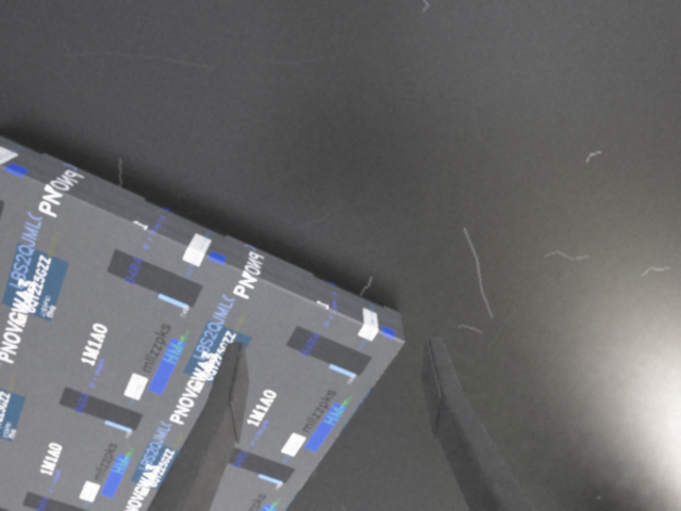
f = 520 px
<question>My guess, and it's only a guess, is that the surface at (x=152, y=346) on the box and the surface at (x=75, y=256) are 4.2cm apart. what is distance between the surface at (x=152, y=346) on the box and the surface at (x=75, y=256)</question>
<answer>About 4.8cm, straight-line.</answer>
